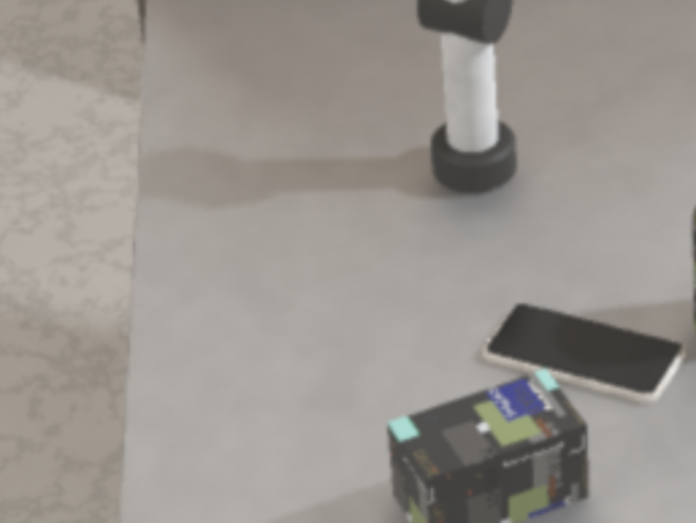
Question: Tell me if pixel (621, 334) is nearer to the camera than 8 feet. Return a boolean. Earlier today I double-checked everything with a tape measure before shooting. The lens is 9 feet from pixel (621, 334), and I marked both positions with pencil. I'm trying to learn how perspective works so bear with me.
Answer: False.

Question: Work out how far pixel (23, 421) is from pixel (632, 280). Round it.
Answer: 4 feet.

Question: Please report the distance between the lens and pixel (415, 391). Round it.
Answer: 9 feet.

